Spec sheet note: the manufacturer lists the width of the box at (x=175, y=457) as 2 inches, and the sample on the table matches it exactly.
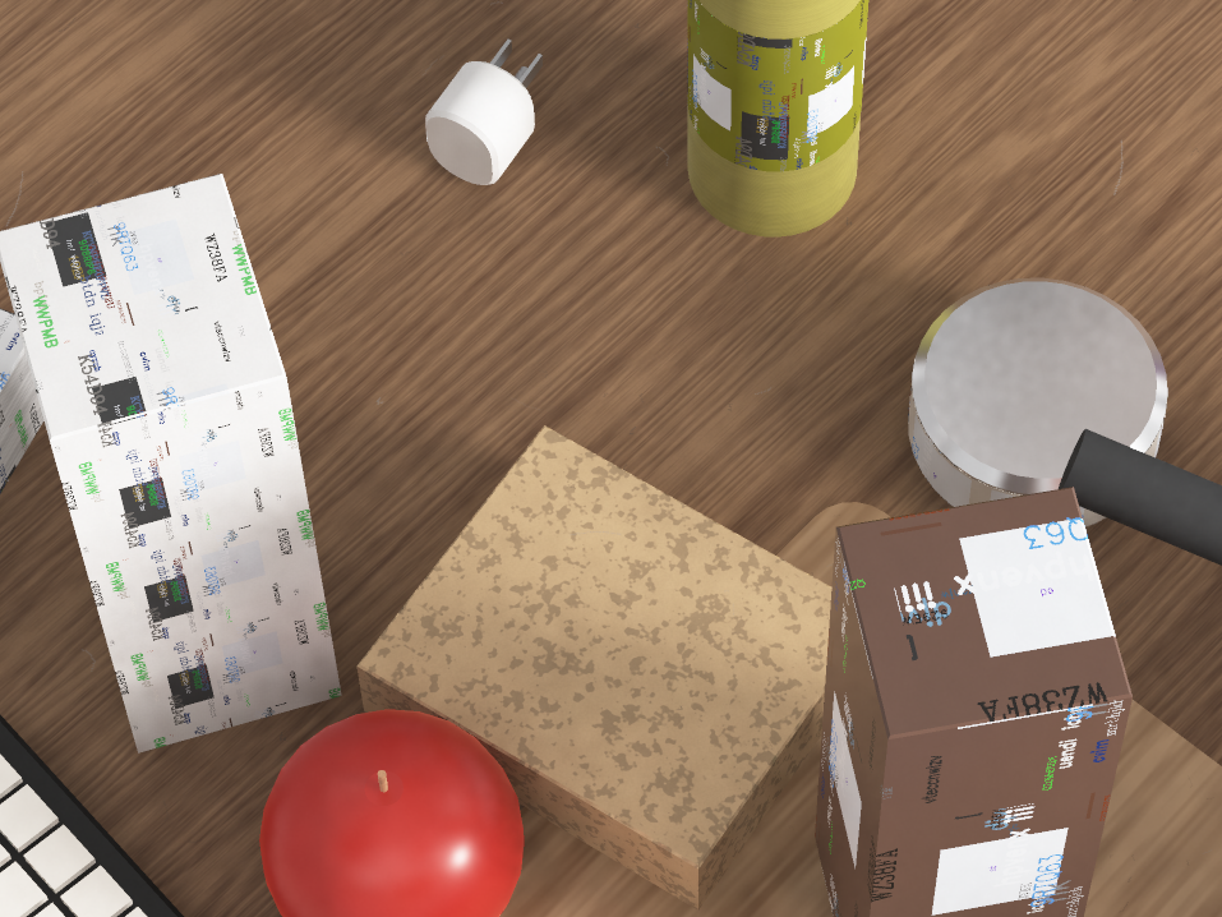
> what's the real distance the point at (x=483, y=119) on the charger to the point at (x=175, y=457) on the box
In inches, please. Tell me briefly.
7.8 inches
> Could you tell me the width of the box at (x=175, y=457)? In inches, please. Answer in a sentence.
That's given as 2 inches.
